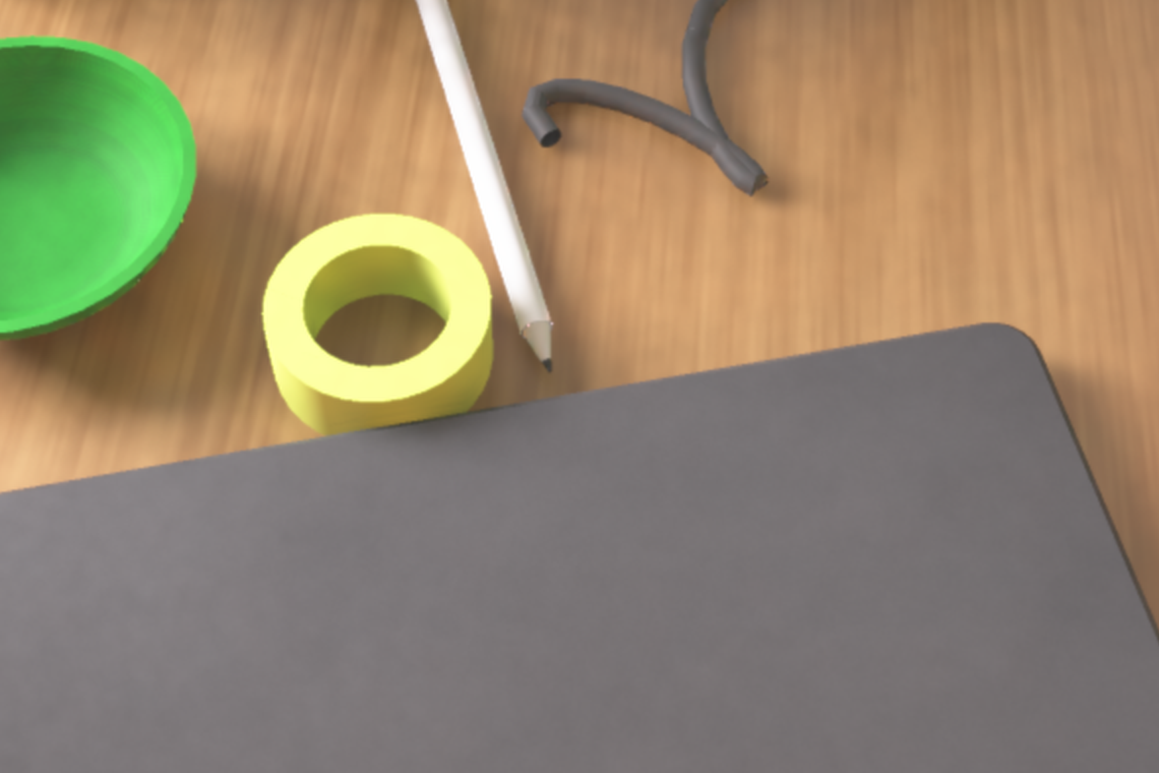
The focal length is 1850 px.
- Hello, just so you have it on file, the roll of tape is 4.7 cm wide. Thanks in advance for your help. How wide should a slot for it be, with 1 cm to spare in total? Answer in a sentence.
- Going by the figure you gave, it's 5.7 cm.
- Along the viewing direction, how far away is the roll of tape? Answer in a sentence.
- That's 41.1 cm.
